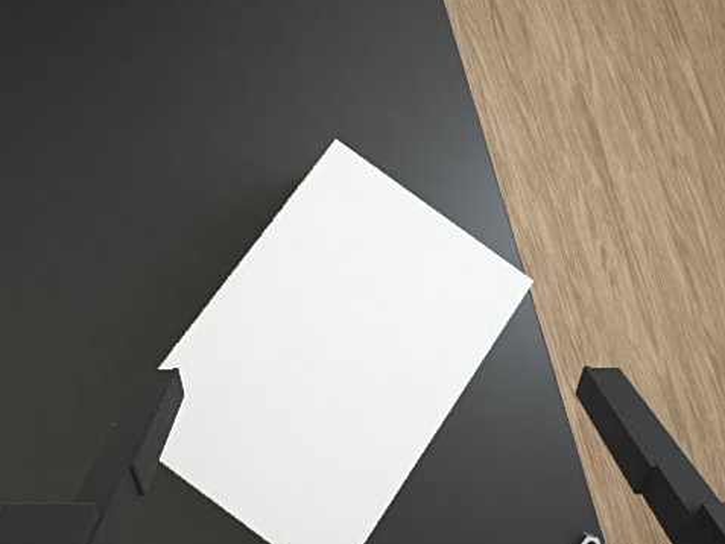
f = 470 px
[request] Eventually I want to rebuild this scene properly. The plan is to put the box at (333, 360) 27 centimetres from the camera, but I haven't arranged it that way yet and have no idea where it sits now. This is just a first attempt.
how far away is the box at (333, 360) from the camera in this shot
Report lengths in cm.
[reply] 25.9
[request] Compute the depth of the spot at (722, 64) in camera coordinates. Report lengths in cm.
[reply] 133
